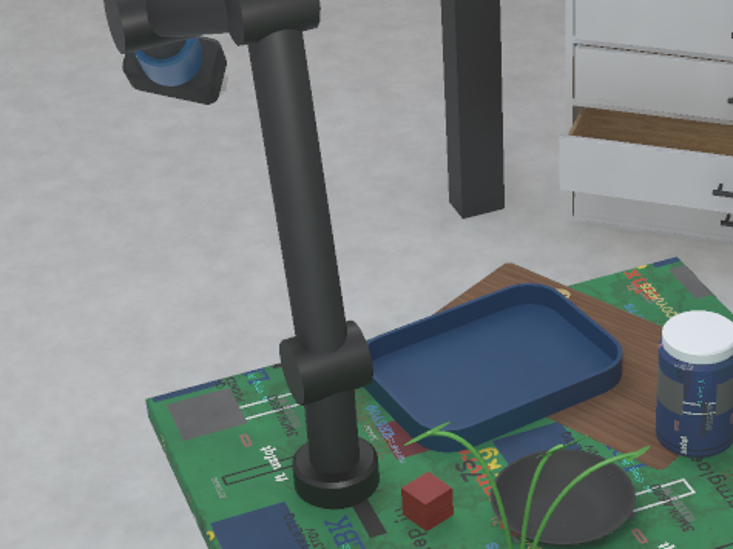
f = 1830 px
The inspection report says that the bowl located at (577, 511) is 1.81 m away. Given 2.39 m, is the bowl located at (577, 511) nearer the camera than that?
Yes
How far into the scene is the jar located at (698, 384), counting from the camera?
About 1.81 m
